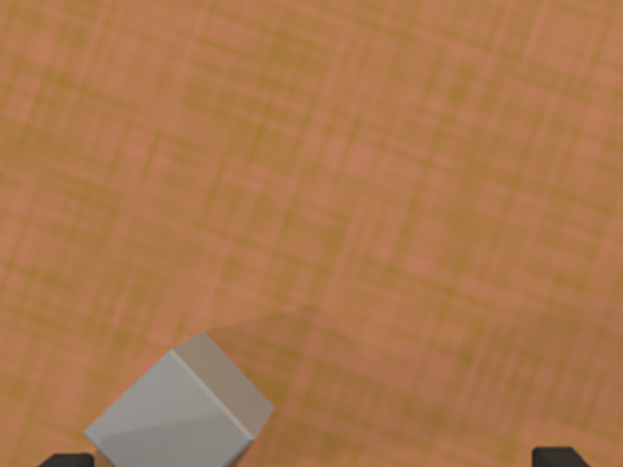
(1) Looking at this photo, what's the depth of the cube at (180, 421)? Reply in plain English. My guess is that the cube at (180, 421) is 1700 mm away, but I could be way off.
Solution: Roughly 150 mm.
